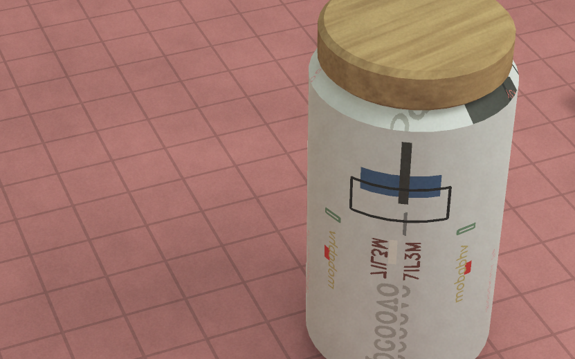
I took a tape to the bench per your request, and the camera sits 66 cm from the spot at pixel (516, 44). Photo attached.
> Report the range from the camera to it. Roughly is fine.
66 cm.
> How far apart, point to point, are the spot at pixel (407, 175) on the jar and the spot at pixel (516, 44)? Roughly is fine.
26 cm.
